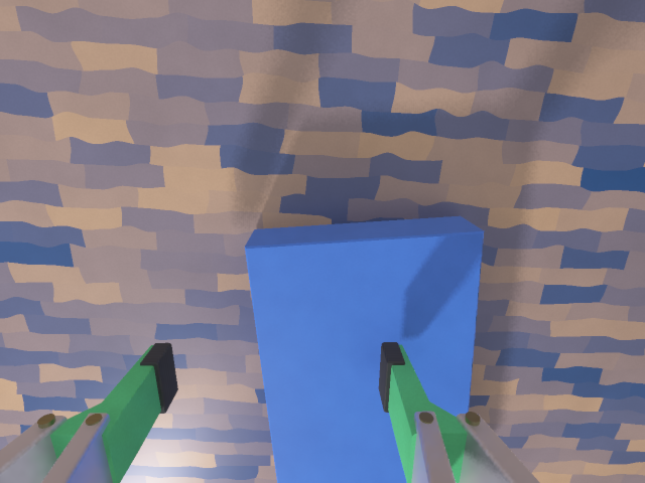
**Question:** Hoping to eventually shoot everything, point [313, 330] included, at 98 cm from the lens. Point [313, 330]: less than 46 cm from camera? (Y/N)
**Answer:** Y

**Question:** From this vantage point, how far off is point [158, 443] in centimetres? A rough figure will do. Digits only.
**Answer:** 22

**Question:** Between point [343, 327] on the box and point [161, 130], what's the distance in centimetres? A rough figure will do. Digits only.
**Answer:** 12

